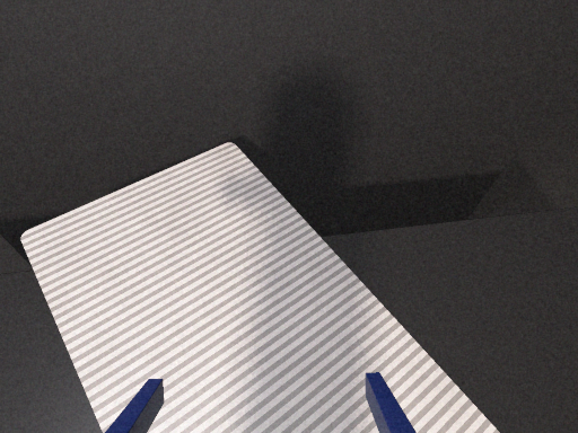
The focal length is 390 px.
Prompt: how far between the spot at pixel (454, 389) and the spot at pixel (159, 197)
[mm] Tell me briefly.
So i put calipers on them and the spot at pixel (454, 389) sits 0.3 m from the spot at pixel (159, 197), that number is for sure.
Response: Straight line: 300 mm.

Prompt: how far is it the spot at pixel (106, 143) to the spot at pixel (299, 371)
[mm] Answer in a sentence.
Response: I get 389 mm.

